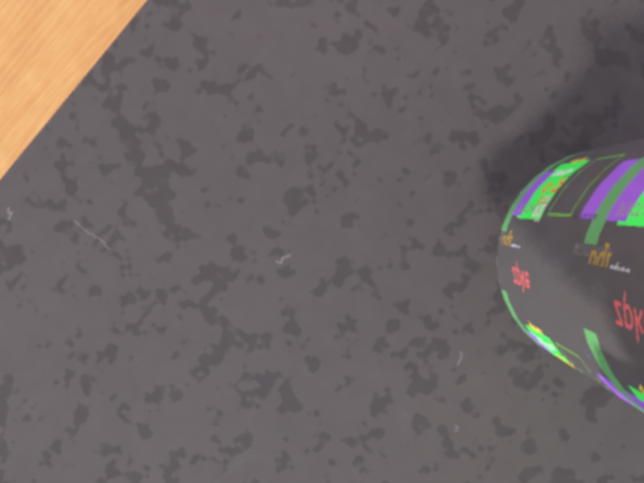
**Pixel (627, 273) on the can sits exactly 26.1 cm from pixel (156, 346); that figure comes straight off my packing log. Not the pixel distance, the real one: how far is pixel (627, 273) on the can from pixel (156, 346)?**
26.1 cm

